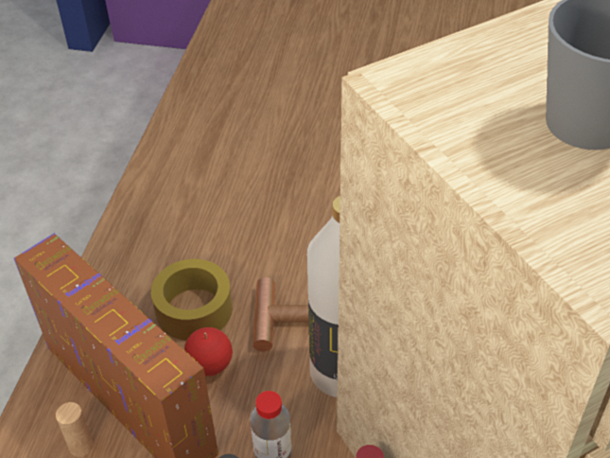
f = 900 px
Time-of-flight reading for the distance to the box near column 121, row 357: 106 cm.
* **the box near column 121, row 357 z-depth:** 106 cm
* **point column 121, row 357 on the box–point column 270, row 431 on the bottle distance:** 21 cm
